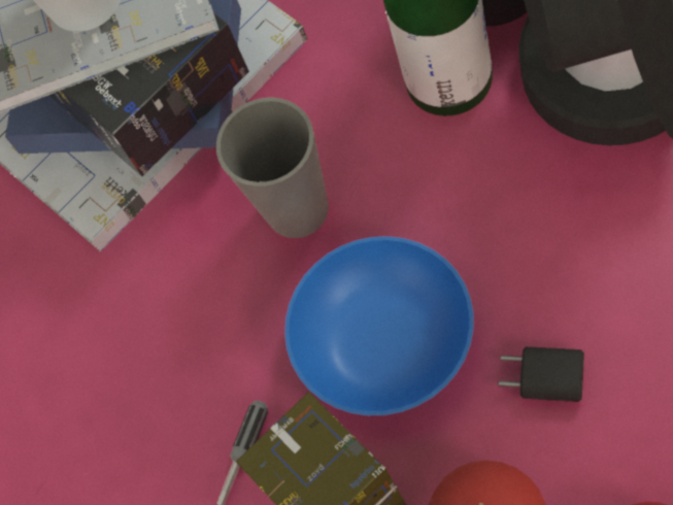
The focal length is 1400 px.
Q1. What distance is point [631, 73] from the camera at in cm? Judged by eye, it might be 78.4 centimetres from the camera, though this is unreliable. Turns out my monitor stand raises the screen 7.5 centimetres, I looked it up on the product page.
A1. 100.5 centimetres

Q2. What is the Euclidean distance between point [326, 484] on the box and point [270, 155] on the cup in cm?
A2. 28.8 centimetres

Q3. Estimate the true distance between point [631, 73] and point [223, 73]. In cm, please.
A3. 29.8 centimetres

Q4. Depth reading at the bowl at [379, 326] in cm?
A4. 101.8 centimetres

